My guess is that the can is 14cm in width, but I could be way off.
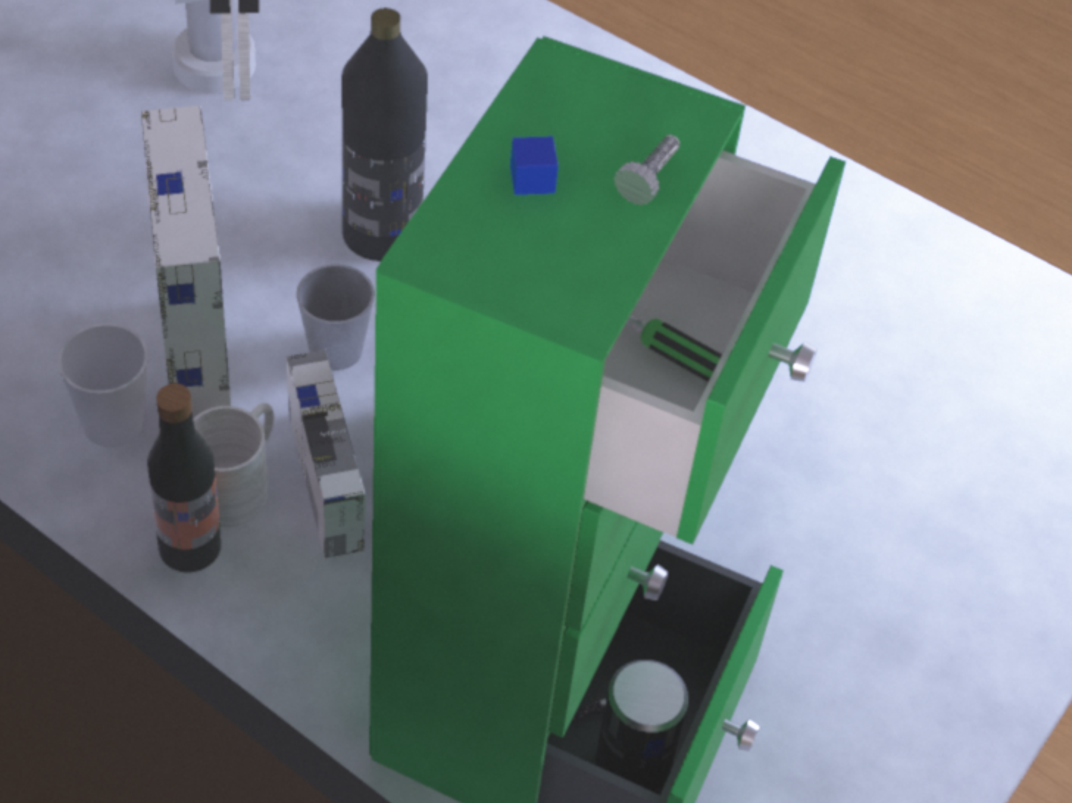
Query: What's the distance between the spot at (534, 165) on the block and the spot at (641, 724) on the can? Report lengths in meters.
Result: 0.56 m
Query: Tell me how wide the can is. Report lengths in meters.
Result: 0.06 m
